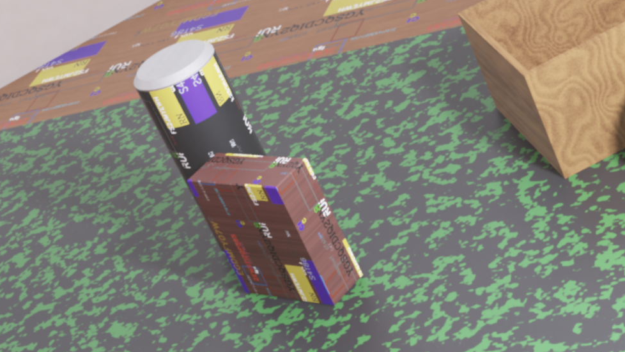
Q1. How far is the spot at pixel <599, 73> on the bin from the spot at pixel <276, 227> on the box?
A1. 8.1 inches

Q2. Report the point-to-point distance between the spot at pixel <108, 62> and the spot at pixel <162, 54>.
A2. 100.8 inches

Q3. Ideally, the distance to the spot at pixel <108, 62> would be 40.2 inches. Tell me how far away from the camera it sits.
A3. 140.4 inches

